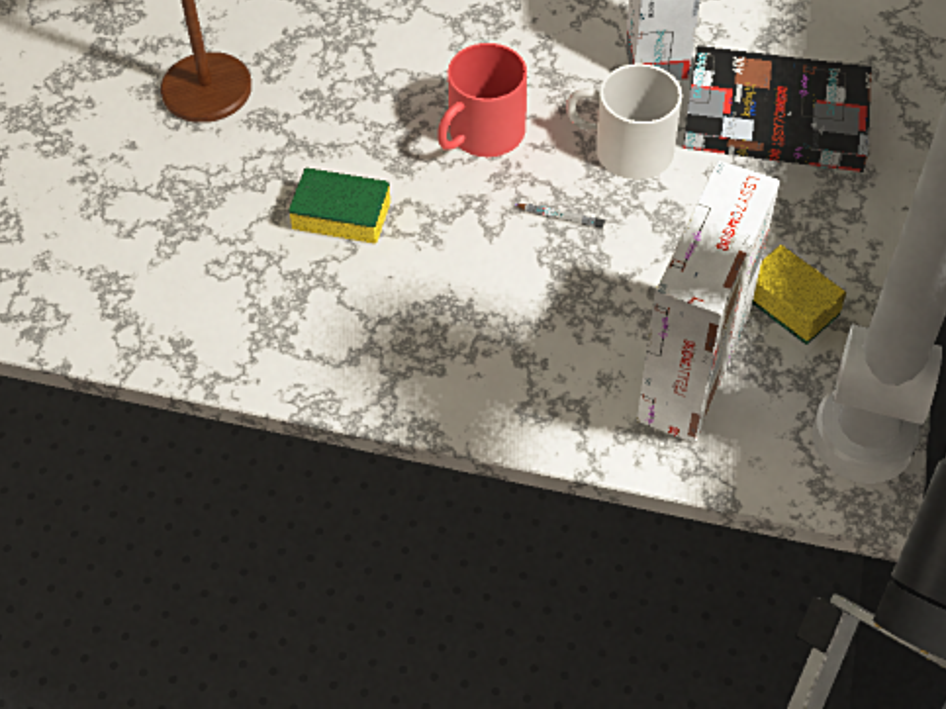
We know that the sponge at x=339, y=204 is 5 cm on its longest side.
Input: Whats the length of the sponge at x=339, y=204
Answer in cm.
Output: 5
